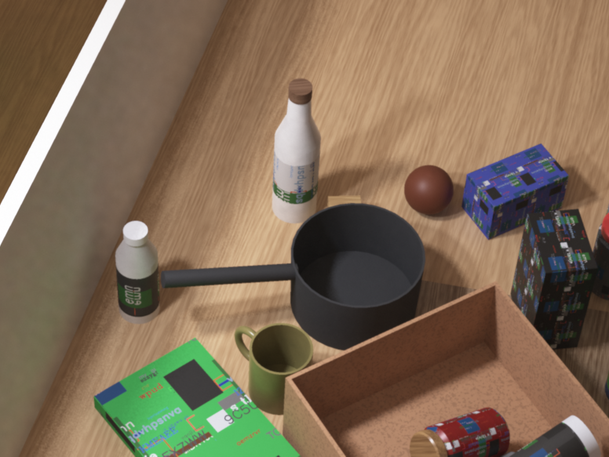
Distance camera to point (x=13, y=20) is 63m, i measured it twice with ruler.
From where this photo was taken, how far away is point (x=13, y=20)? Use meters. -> About 4m, going by the photo. Is 63m a typo?
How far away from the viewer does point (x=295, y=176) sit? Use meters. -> 2.35m.
